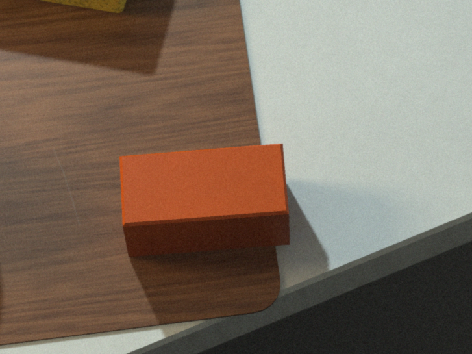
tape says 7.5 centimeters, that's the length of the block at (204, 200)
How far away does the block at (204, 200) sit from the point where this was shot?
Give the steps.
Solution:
True size = 7.5 cm (given)
Endpoints: (122, 206), (286, 194)
Apparent size = √((286 − 122)² + (206 − 194)²) = 164 px
Focal length ≈ 1970 px
Distance from the camera = focal length × true size ÷ apparent size = 1970 × 7.5 ÷ 164 = 90.1 cm
